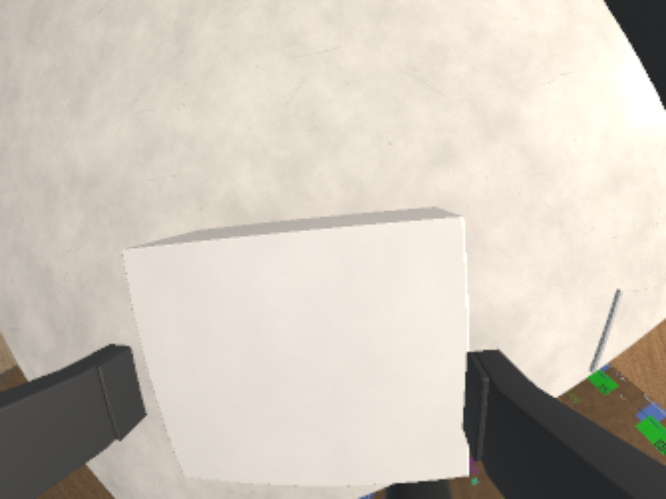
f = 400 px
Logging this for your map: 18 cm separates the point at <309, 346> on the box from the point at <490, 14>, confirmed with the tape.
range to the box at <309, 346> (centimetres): 13
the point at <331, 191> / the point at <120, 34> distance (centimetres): 17
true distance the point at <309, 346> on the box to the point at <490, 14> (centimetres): 18
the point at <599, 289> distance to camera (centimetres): 18
